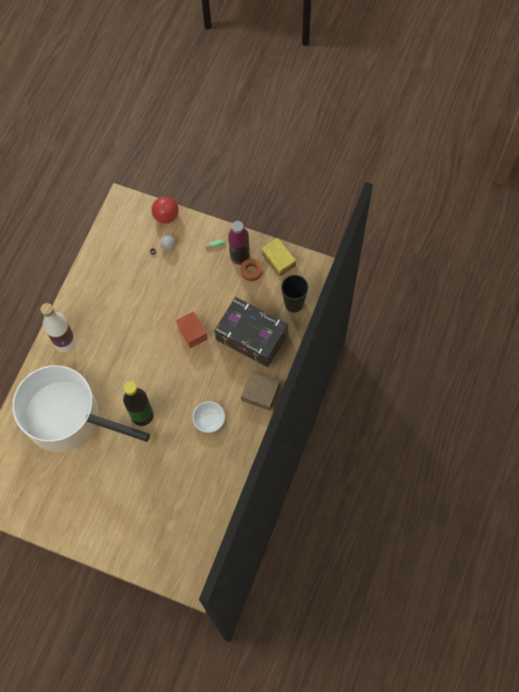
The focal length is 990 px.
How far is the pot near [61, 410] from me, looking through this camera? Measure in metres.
Roughly 2.61 meters
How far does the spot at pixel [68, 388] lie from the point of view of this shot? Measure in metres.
Roughly 2.63 meters
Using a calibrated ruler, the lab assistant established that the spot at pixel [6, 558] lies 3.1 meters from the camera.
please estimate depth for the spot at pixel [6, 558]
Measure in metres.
3.1 meters
